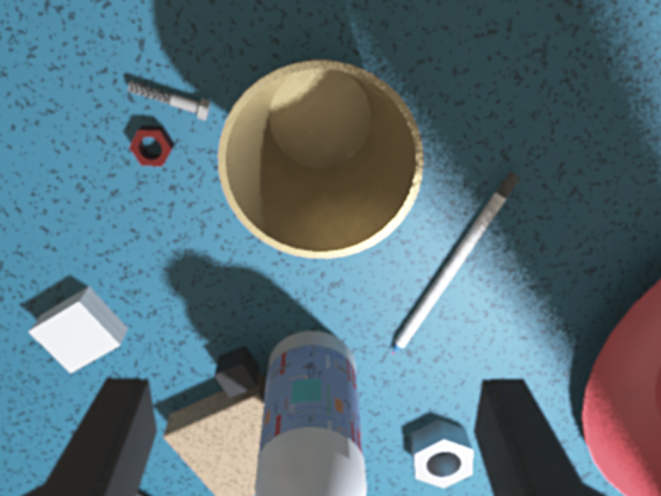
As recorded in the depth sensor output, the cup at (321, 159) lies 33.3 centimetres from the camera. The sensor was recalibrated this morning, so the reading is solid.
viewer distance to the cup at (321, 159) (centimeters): 33.3
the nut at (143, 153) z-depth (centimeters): 32.7
